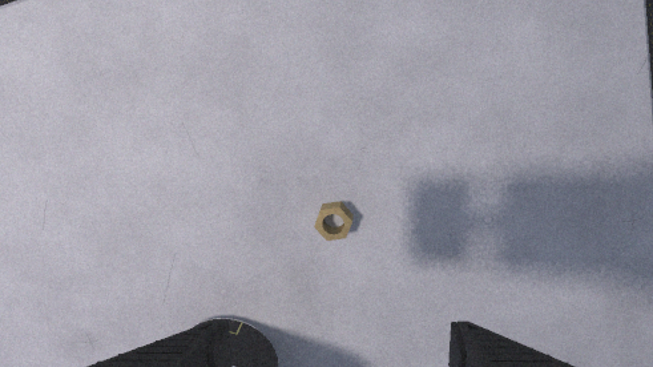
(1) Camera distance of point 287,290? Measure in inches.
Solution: 11.2 inches, roughly.
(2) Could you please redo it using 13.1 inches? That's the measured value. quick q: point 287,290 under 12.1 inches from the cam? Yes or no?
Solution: No
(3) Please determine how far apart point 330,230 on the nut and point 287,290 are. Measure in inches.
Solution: It comes to 2.4 inches.
